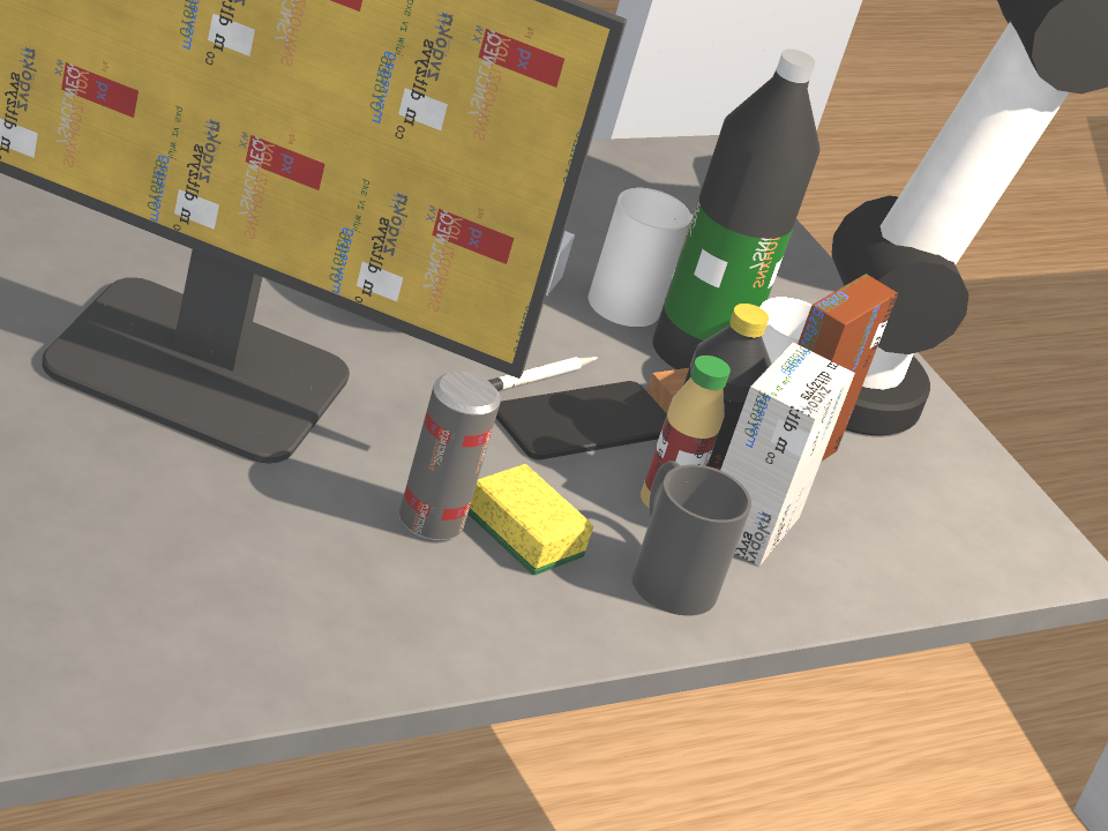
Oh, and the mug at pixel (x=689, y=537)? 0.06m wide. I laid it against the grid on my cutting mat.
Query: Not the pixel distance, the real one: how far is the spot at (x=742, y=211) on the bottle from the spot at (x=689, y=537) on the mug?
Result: 0.31m
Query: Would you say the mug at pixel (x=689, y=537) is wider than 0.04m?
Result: yes
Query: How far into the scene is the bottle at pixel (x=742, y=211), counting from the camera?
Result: 1.92m
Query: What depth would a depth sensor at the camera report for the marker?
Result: 1.94m
